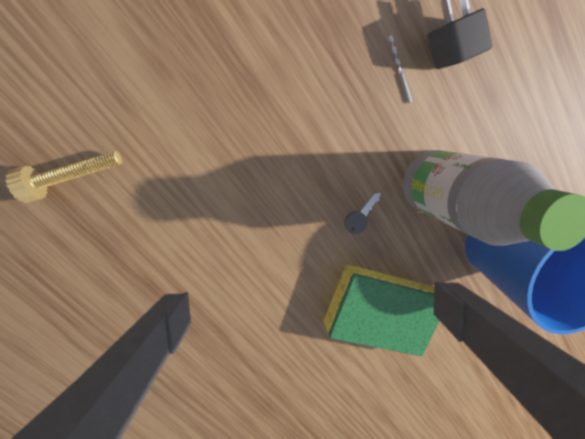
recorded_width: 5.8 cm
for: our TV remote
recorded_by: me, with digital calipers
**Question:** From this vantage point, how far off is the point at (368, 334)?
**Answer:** It's about 28.8 cm away.

